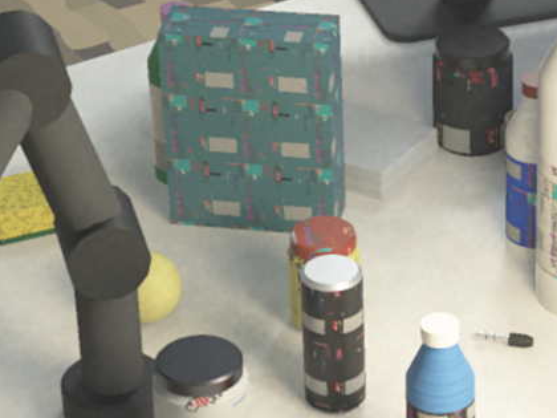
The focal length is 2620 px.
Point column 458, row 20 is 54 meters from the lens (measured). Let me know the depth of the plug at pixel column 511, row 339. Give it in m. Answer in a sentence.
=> It's 2.3 meters away.
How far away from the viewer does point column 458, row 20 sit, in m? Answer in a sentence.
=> About 2.9 meters, going by the photo. Is 54 meters a typo?
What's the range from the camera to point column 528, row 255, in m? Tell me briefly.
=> 2.4 meters.
